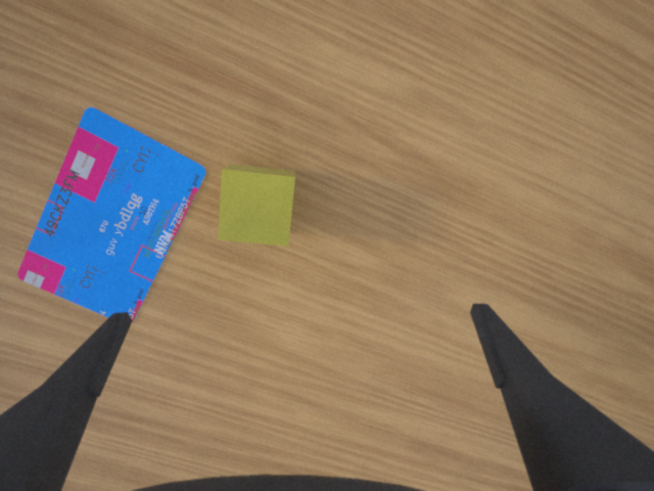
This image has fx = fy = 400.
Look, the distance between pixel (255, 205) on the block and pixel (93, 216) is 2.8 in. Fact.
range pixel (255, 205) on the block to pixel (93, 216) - 2.8 in
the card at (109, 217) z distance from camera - 6.4 in
